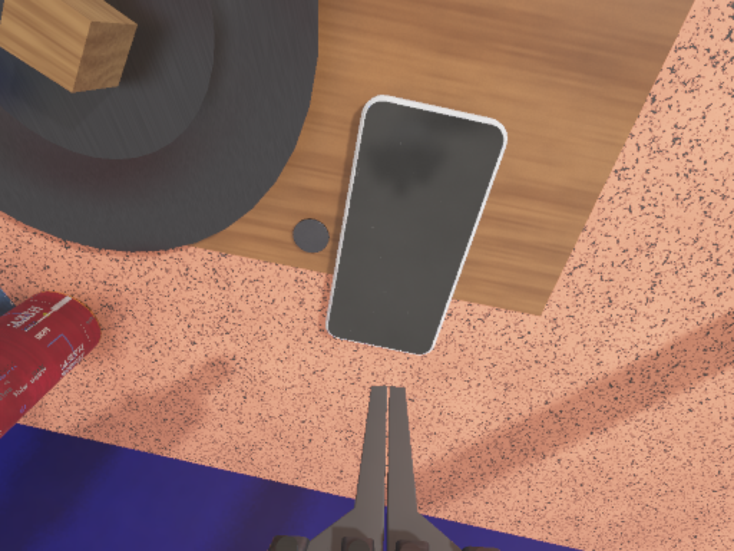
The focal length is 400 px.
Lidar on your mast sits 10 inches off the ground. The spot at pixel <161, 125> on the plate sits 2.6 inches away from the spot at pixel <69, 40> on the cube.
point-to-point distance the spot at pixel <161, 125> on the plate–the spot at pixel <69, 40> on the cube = 2.6 inches
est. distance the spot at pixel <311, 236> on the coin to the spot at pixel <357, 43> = 5.2 inches
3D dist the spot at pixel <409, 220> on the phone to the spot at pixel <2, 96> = 11.4 inches
